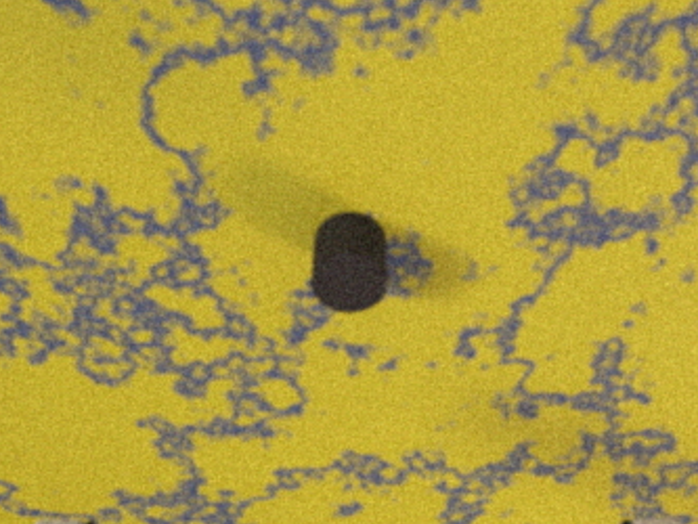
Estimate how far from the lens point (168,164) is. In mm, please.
157

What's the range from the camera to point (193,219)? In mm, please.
165

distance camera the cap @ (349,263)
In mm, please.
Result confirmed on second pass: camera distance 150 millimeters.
150

